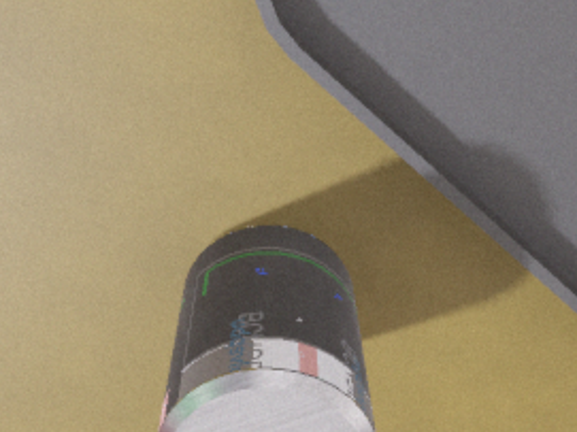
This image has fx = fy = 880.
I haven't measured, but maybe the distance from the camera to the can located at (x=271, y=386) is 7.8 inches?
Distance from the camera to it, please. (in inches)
10.8

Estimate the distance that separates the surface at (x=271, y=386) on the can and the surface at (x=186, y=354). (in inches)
1.7

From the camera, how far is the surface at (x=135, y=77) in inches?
13.5

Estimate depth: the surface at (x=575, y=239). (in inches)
14.7

